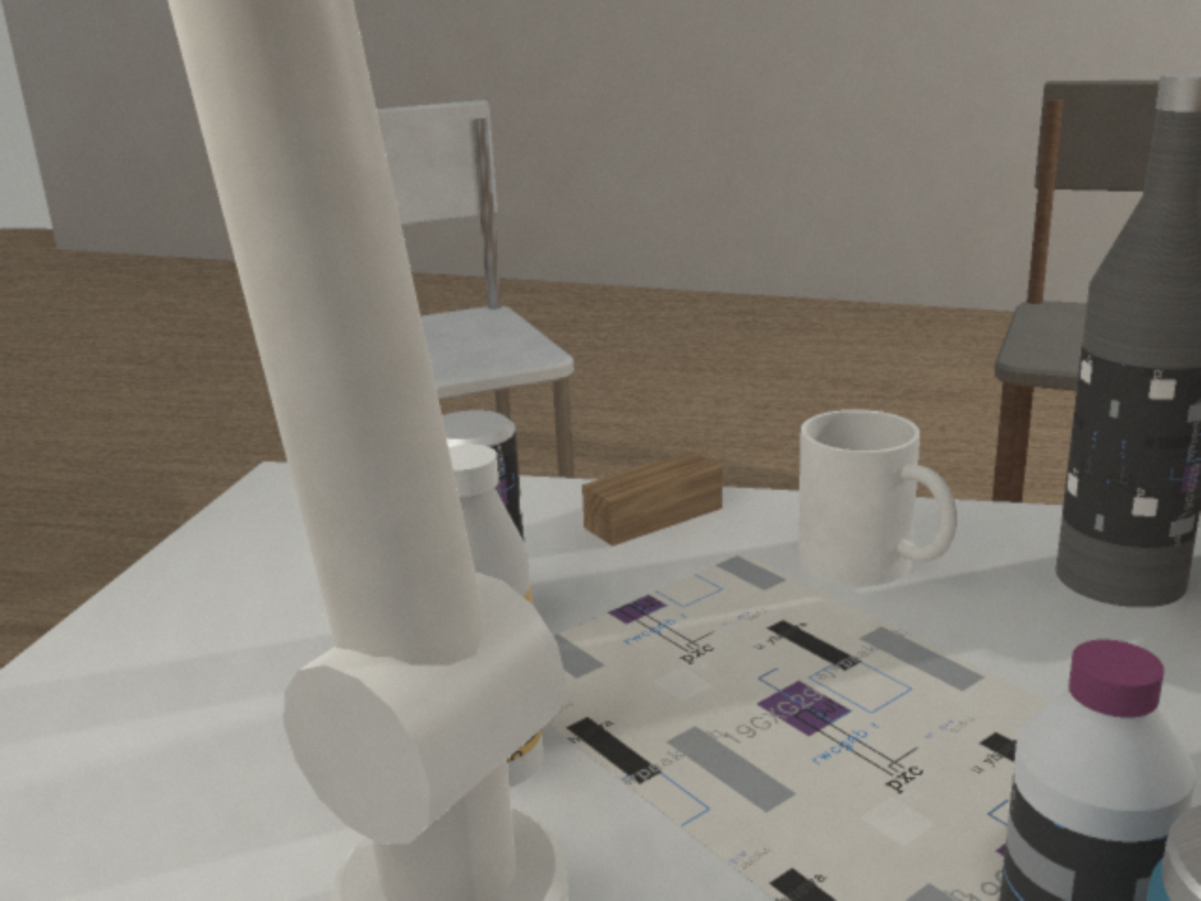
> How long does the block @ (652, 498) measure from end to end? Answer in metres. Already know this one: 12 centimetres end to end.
0.12 m.
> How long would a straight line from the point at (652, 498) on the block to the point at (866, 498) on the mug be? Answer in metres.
Roughly 0.183 m.
